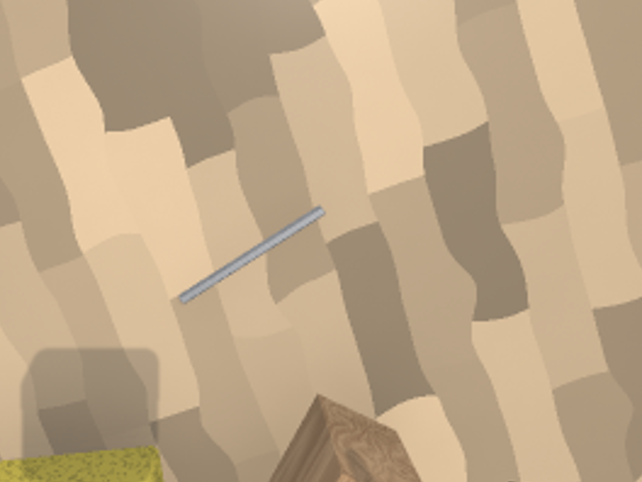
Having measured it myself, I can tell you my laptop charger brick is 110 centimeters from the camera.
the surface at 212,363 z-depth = 22.4 centimeters
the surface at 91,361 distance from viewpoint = 21.7 centimeters
